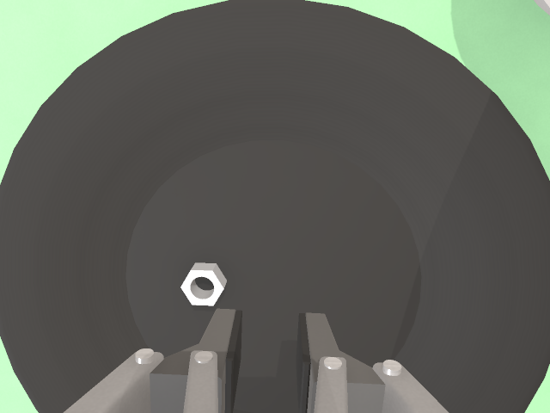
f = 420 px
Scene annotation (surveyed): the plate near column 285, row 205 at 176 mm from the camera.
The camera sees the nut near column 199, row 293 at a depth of 183 mm.
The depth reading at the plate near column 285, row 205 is 176 mm.
